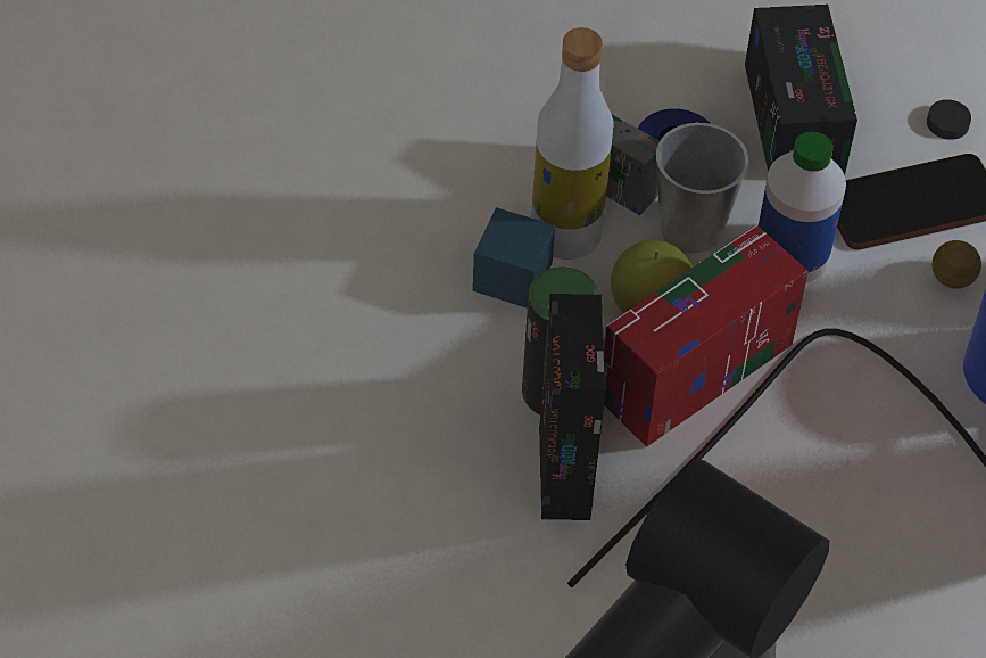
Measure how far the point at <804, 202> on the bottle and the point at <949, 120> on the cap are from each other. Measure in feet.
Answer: 0.8 ft
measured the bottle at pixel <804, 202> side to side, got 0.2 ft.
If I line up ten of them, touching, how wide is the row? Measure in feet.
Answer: 2 ft
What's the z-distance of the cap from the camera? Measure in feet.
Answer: 6.7 ft
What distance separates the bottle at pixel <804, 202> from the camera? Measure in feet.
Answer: 6.1 ft
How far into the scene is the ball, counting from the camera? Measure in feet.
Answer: 6.3 ft
